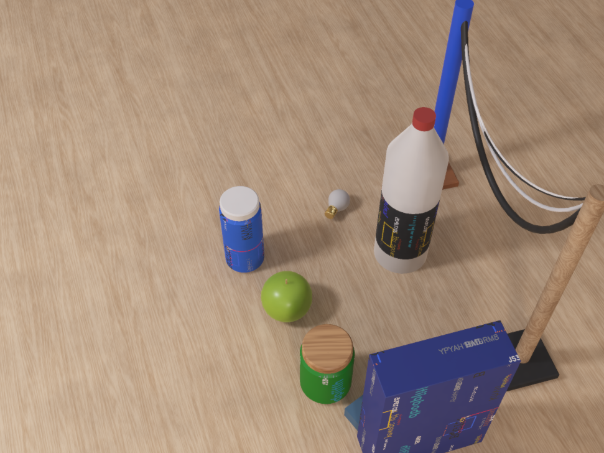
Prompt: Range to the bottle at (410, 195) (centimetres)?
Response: 106 cm or so.

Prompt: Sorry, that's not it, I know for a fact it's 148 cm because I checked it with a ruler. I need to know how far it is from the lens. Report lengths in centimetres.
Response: From what you told me, 148 cm.

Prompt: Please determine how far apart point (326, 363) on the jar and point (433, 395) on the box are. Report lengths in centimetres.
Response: It comes to 25 cm.

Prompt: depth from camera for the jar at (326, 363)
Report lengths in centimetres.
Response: It's 140 cm away.

